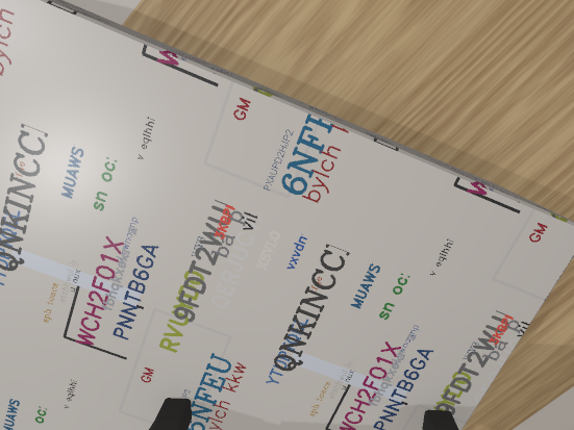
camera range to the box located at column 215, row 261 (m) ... 0.126
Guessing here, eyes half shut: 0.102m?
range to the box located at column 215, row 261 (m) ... 0.126
